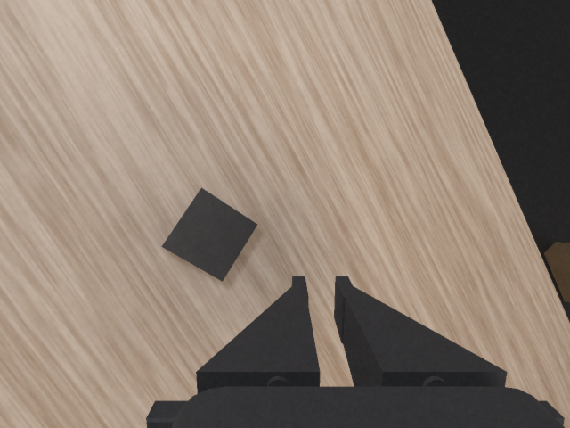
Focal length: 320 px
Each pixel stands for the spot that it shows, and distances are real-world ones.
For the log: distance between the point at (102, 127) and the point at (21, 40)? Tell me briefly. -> Approximately 7.2cm.
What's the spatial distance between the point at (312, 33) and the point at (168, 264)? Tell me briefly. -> Straight line: 23cm.
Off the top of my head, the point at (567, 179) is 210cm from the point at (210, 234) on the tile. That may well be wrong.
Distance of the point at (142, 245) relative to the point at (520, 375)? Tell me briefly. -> 42cm or so.
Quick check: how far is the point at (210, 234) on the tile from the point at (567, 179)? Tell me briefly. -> Around 225.5cm, point to point.
